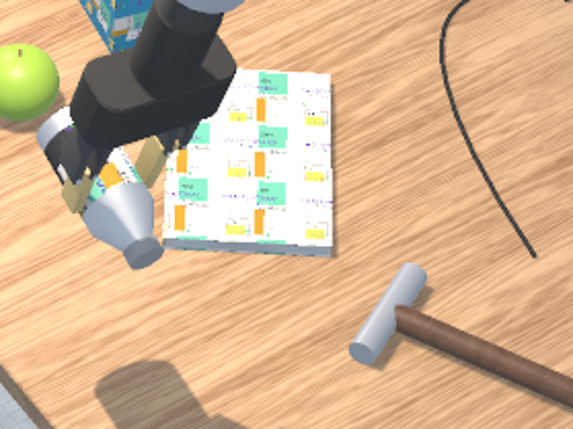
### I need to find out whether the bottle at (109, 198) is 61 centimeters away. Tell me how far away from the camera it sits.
205 centimeters

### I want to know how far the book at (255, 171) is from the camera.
243 centimeters

